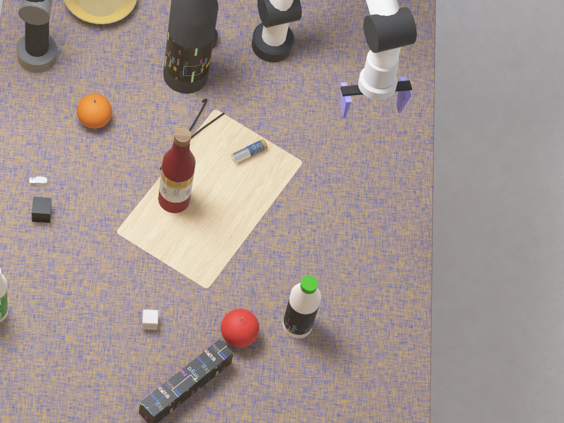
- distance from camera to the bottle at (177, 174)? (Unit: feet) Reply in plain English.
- I'd say 10.7 ft.
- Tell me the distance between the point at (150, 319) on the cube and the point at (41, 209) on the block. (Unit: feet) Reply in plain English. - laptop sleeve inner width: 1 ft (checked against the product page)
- Roughly 1 ft.
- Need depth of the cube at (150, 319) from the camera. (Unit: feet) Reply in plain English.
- Estimated at 10.6 ft.
